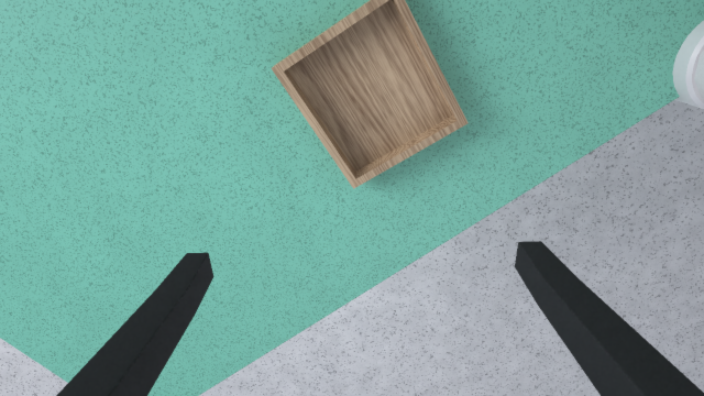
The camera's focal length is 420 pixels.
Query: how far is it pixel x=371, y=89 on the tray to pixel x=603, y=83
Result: roughly 21.8 centimeters
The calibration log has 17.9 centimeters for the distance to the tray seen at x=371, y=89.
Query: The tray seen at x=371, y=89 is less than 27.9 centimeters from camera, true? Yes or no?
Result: yes
